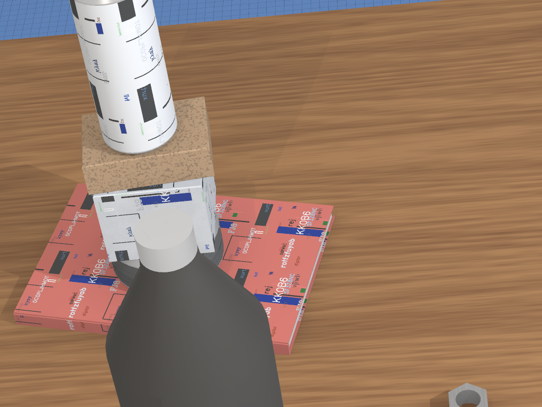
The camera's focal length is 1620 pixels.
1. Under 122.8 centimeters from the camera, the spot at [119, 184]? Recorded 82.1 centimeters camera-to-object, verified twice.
Yes.
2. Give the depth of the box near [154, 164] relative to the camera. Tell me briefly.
The z-distance from the camera to the box near [154, 164] is 81.4 centimeters.
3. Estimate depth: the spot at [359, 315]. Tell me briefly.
The depth of the spot at [359, 315] is 85.2 centimeters.
